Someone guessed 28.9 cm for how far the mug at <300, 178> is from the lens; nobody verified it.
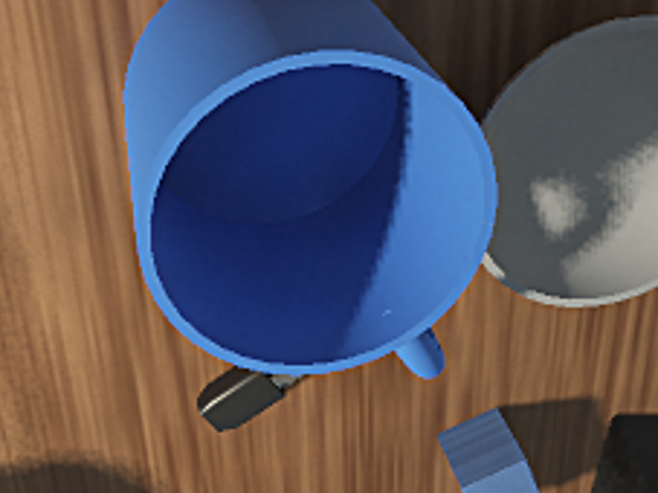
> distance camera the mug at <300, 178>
31.2 cm
